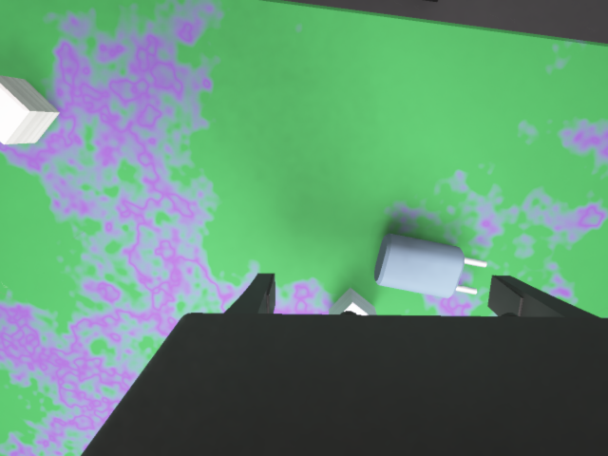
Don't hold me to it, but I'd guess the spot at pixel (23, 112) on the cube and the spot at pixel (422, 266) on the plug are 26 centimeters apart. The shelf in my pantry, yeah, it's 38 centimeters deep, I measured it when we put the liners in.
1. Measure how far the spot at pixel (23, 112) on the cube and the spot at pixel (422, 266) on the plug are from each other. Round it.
24 centimeters
